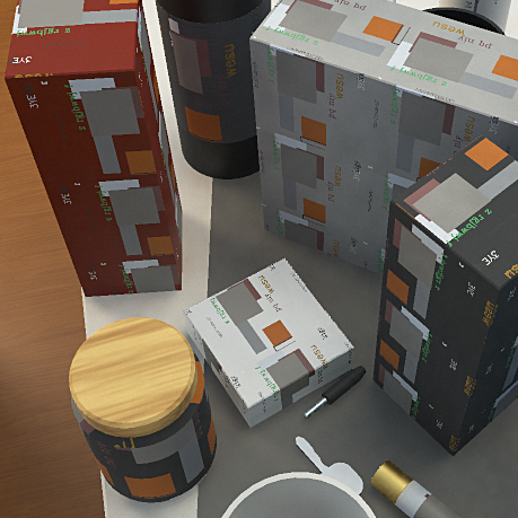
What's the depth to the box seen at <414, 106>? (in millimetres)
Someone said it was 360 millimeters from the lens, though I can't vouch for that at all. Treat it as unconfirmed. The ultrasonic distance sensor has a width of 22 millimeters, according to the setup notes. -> 509 millimeters
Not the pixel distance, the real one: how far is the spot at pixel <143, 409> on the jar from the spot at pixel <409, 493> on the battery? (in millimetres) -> 165 millimeters
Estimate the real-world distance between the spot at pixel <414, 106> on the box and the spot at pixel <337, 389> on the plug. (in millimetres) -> 189 millimeters
